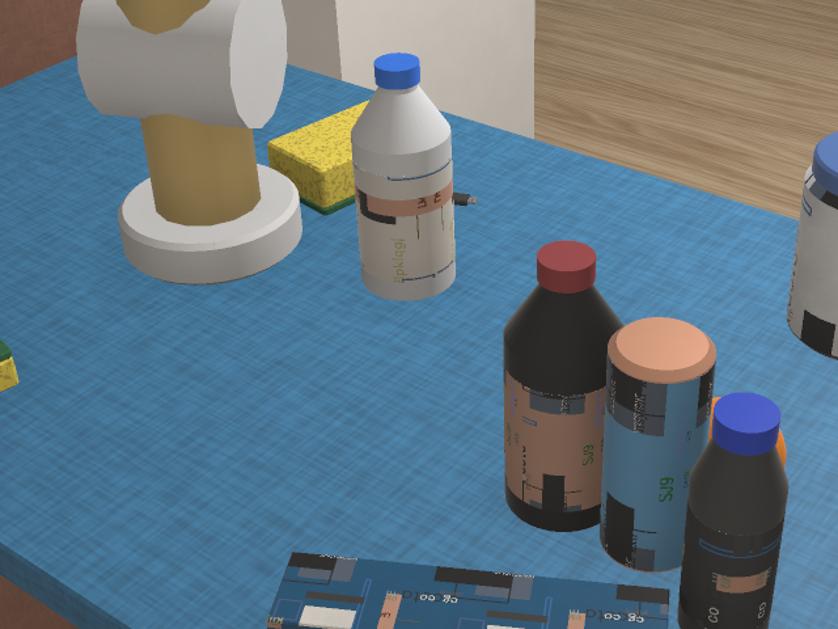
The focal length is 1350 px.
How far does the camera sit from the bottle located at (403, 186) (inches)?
About 35.1 in from the camera.
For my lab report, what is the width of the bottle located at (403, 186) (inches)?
The bottle located at (403, 186): about 2.6 in.
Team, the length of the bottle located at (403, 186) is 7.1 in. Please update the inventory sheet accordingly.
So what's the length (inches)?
7.1 in, as you mentioned.
